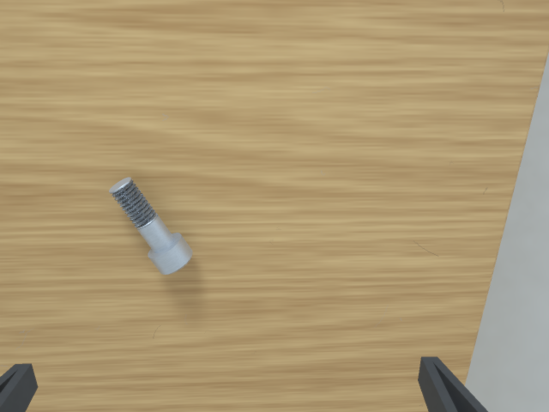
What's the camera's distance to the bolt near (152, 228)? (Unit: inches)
~7.3 inches
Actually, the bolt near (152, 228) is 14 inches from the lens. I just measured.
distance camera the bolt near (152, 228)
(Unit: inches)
14 inches
